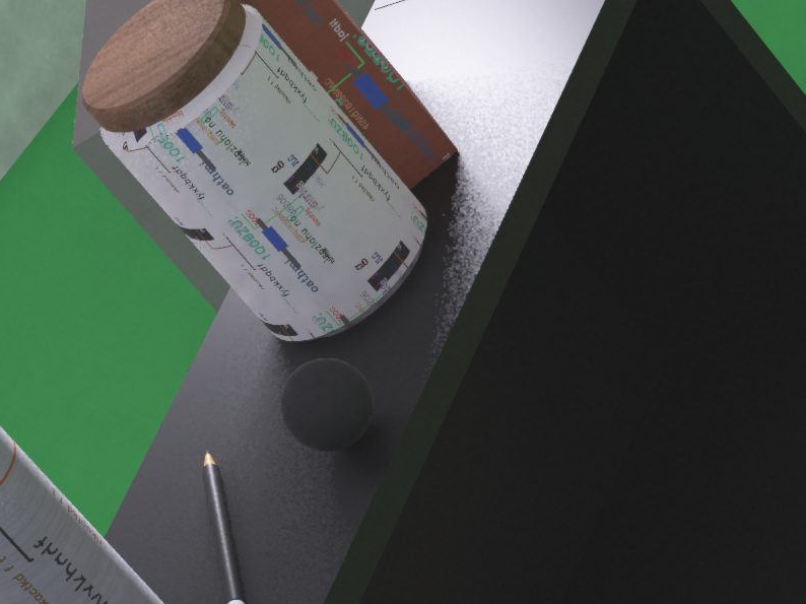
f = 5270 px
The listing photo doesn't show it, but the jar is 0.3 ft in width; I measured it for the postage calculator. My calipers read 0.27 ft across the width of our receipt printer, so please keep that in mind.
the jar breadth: 0.3 ft
